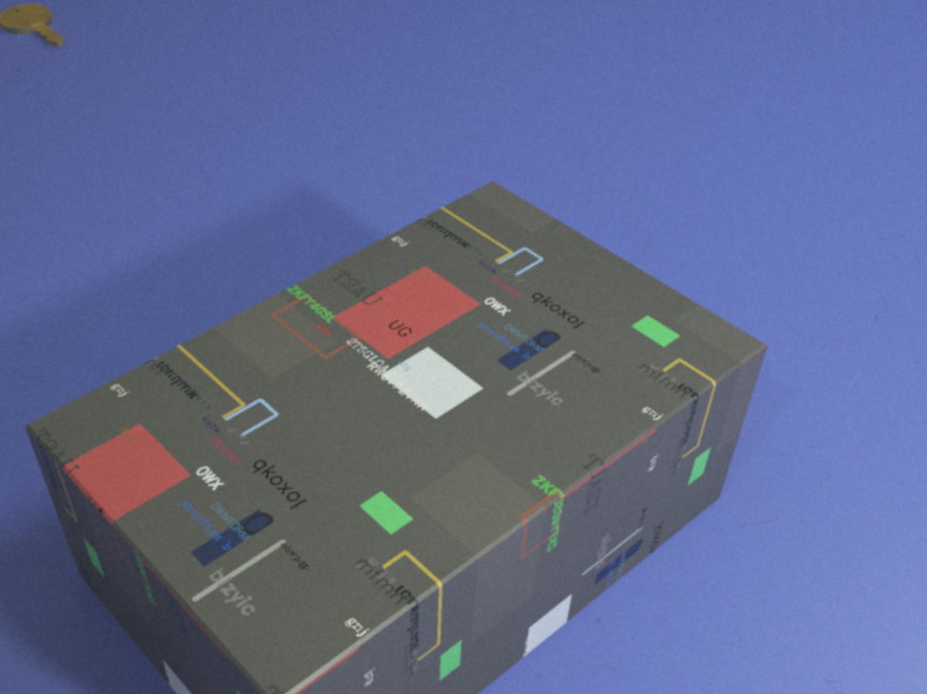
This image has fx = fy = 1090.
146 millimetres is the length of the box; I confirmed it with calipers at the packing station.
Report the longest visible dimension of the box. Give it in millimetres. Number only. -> 146
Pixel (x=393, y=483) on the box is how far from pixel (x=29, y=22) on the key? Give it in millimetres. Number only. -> 350
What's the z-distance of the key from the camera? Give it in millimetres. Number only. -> 468
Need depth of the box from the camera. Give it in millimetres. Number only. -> 216
